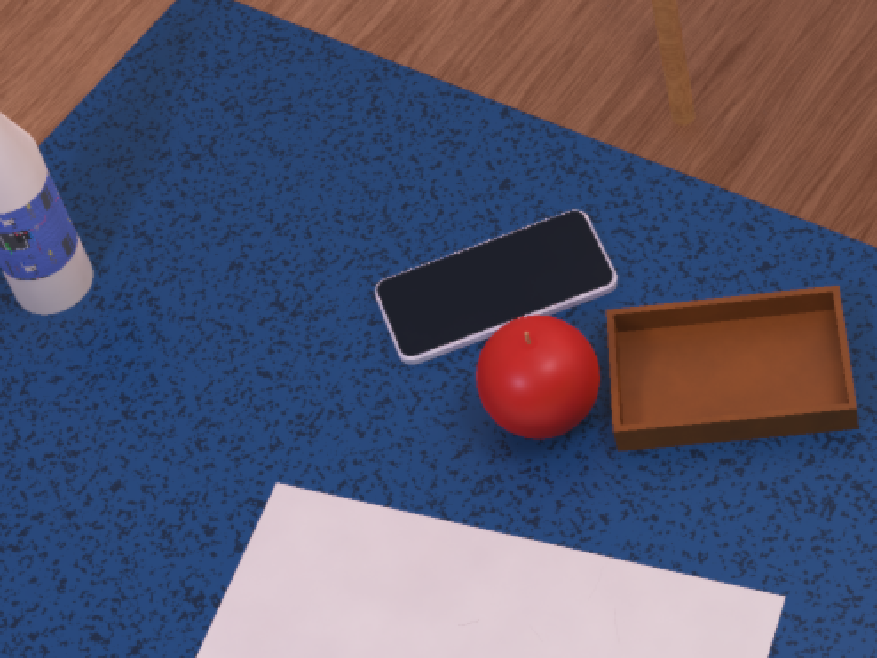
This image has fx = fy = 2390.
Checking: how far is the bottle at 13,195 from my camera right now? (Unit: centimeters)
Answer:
about 166 centimeters
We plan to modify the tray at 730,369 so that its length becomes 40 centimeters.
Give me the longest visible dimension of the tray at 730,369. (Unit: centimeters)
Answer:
about 16 centimeters
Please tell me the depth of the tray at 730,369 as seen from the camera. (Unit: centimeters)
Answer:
about 158 centimeters
